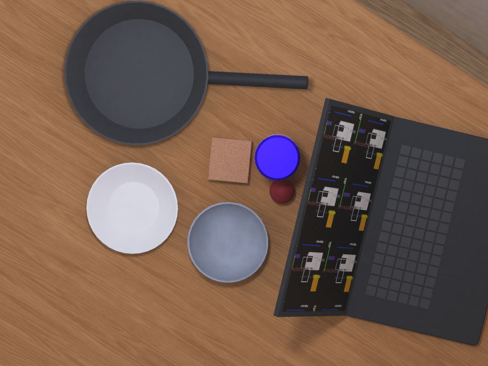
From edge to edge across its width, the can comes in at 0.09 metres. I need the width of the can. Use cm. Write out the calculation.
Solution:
Physical span ≈ 9.0 cm (from the question)
Answer: 9.0 cm
